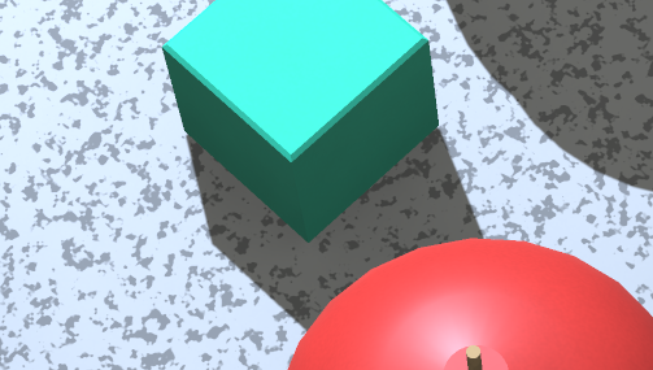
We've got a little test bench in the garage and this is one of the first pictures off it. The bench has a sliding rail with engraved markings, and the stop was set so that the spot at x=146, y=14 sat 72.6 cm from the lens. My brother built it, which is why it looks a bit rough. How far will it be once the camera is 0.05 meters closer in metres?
0.676 meters.

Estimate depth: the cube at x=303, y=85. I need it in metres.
0.669 meters.

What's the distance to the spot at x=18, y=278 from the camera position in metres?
0.699 meters.

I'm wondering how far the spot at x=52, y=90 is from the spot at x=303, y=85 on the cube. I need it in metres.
0.075 meters.

